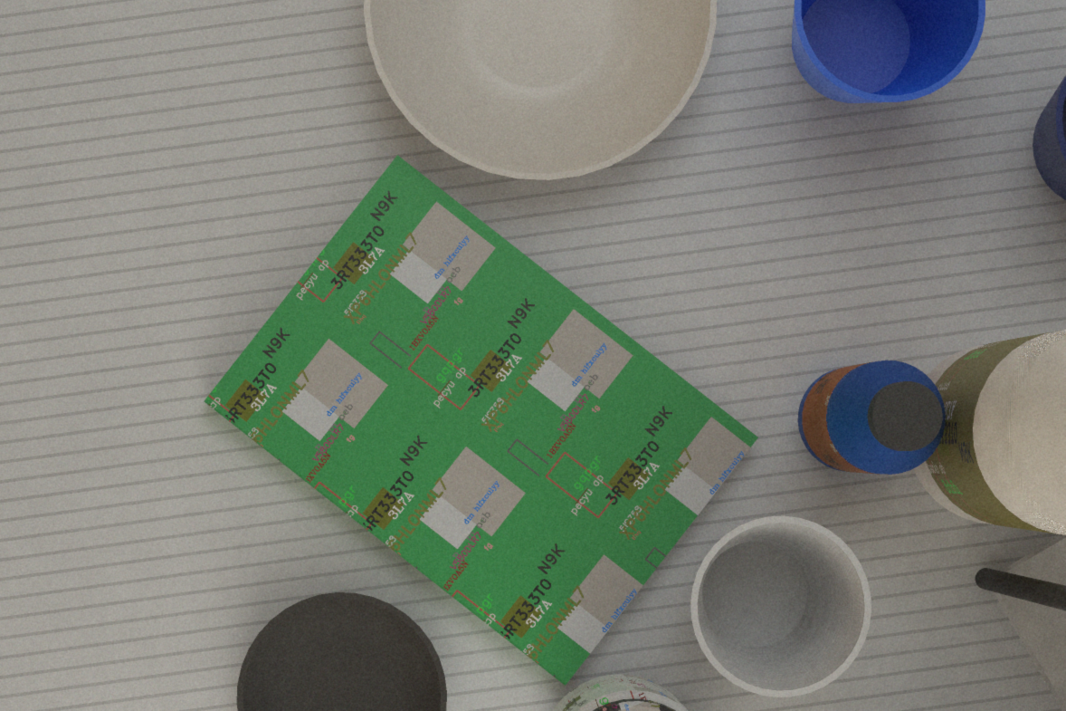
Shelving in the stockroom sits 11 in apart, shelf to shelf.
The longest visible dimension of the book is 9 in.
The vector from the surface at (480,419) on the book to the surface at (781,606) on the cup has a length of 7 in.
